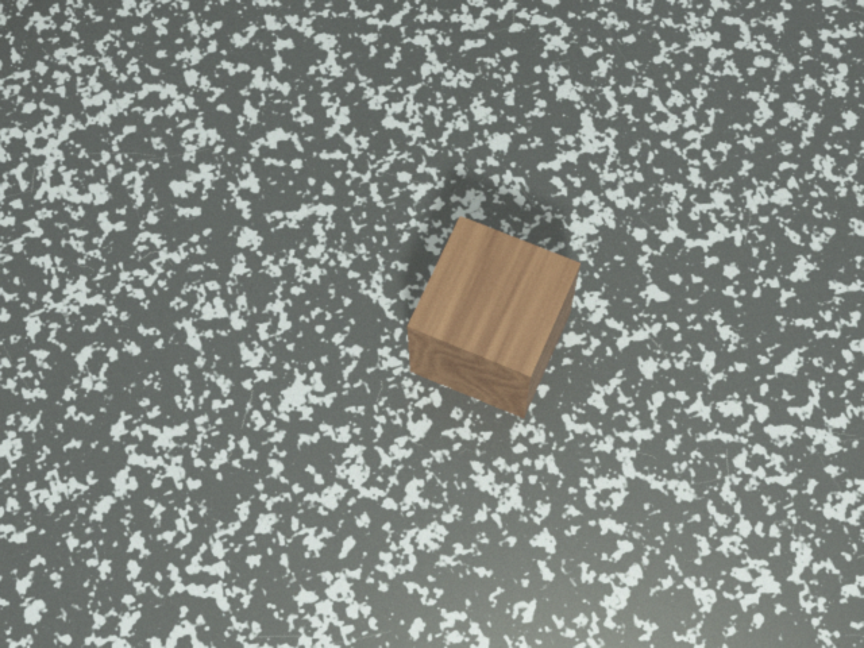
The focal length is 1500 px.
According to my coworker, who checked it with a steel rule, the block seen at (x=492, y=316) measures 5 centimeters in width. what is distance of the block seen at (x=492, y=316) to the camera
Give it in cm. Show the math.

Real size ≈ 5.0 cm (given)
Endpoints: (425, 289), (557, 343)
Size in the image = sqrt((557 - 425)^2 + (343 - 289)^2) = 143 px
Depth = focal length * real size / size in the image = 1500 * 5.0 / 143 = 52.4 cm
